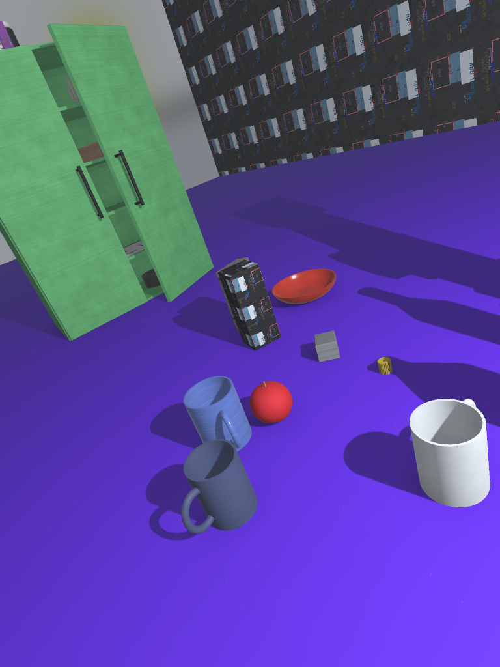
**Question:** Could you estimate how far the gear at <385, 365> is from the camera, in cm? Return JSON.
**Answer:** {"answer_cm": 71.7}

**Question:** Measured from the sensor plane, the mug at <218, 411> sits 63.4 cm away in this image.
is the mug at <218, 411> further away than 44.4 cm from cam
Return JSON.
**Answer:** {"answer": true}

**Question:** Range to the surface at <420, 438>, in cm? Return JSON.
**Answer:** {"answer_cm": 45.5}

